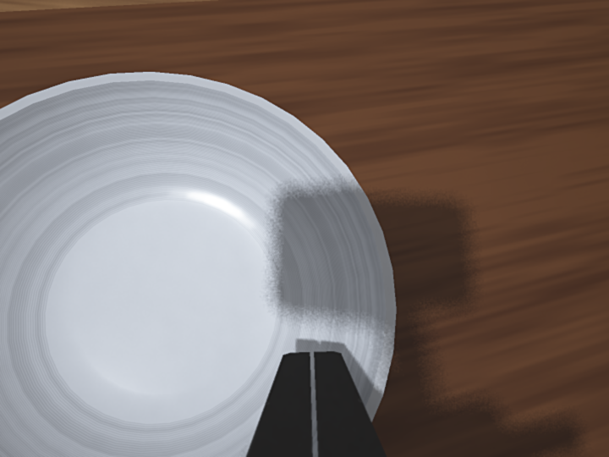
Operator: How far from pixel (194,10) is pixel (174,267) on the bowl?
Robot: about 11 centimeters
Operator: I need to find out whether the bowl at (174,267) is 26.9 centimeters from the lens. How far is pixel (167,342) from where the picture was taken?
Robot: about 12.4 centimeters
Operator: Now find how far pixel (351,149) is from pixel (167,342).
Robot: about 9.8 centimeters
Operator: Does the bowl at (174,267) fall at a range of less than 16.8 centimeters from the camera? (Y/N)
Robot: Y
